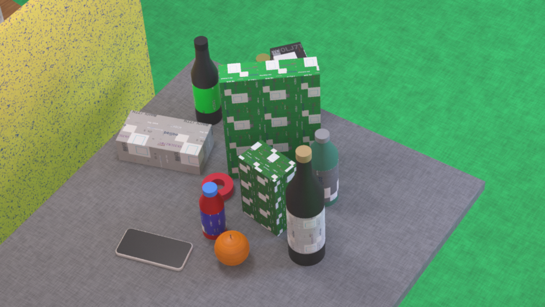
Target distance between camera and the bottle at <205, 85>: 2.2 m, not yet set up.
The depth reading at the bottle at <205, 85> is 2.66 m.
